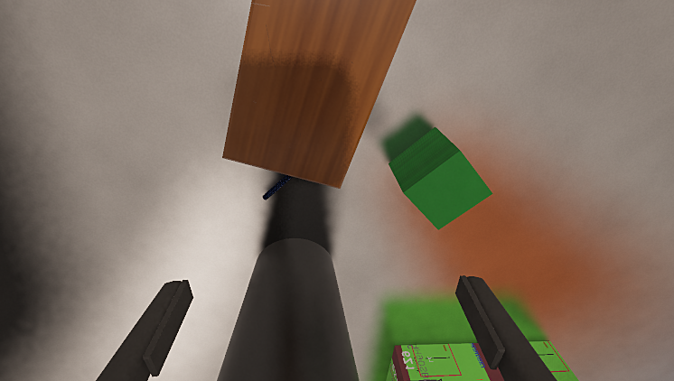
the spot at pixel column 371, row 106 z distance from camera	11.3 cm
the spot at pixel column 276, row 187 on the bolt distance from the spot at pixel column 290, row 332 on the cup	6.5 cm
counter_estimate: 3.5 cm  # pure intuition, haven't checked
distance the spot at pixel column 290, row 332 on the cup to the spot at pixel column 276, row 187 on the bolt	6.5 cm
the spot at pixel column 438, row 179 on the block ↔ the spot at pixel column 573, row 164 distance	8.9 cm
